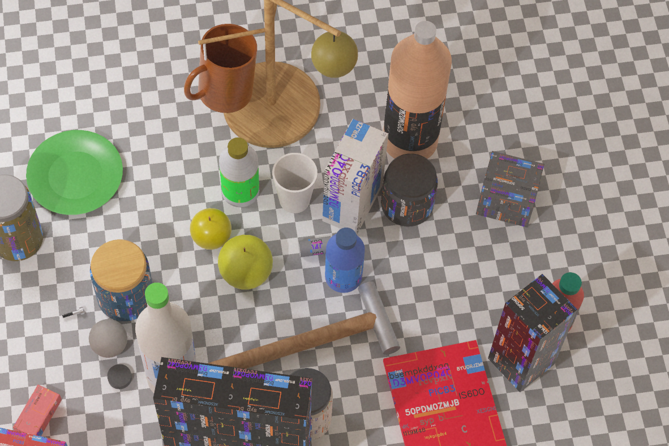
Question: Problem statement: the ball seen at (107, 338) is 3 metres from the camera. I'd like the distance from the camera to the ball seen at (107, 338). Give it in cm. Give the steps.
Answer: Distance ≈ 300.0 cm (from the question)
There's nothing to calculate: the depth is 300.0 cm.
